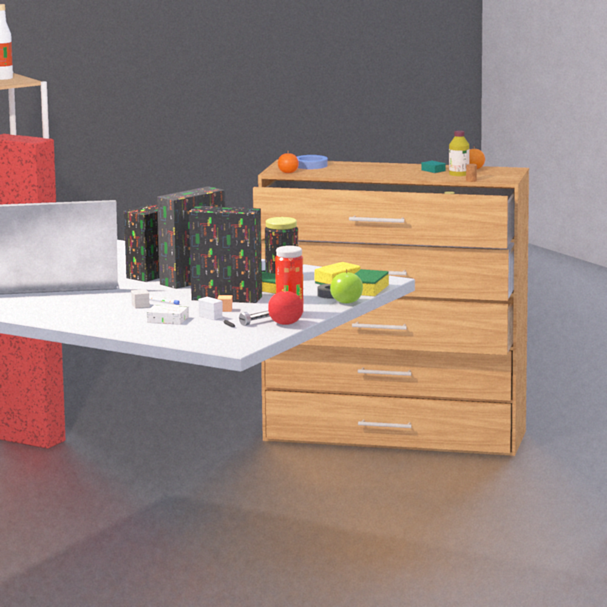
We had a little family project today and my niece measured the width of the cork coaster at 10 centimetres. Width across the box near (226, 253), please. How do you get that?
Depth ≈ 551.8 cm
Endpoints: (190, 255), (261, 254)
Size in pixels = √((261 - 190)² + (255 - 254)²) = 71 px
Focal length ≈ 2380 px
True size = depth · size in pixels / focal length = 551.8 · 71 / 2380 = 16.5 cm
